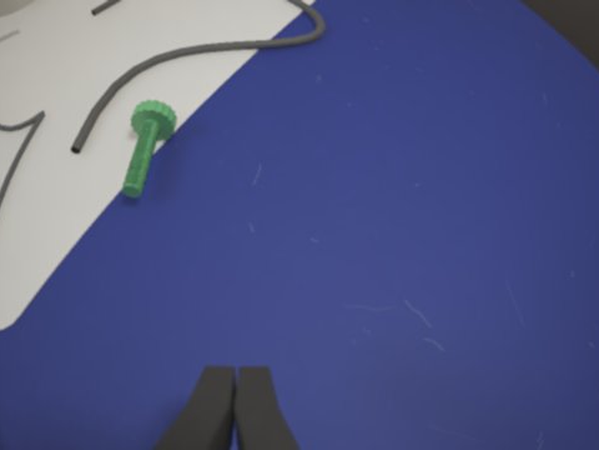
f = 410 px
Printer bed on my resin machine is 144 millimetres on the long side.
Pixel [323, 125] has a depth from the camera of 221 millimetres.
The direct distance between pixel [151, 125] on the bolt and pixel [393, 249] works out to 132 millimetres.
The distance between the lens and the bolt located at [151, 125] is 190 millimetres.
